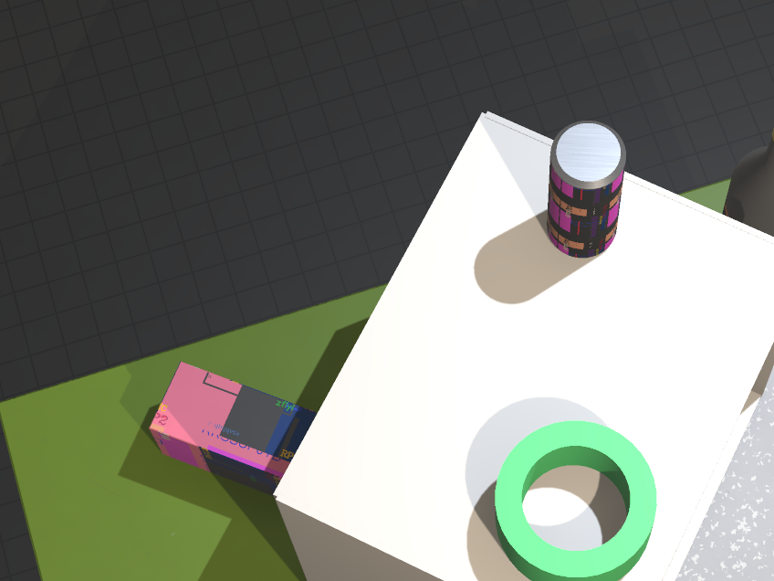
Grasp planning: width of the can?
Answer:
approximately 0.05 m
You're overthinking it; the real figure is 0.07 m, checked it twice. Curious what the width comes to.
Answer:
0.07 m
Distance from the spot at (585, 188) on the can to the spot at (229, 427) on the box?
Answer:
approximately 0.65 m
